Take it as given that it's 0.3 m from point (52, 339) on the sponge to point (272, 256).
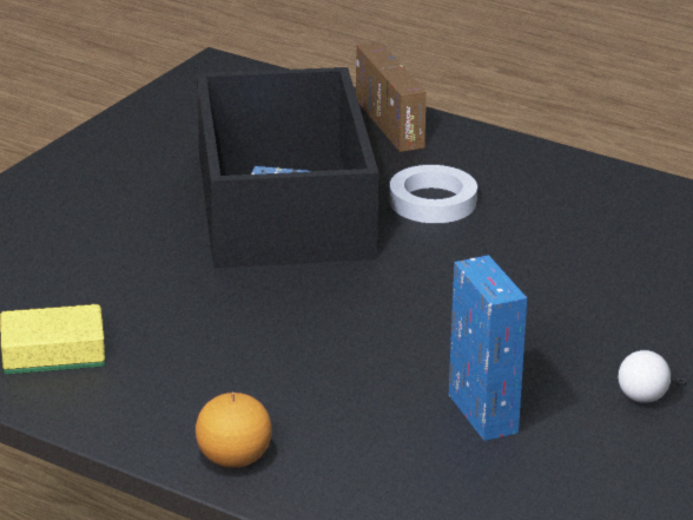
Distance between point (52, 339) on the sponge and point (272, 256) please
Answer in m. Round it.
0.3 m.
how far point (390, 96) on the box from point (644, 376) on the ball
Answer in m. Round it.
0.6 m.
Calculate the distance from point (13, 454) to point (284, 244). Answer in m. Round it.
1.3 m.
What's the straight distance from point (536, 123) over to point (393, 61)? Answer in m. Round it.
2 m.
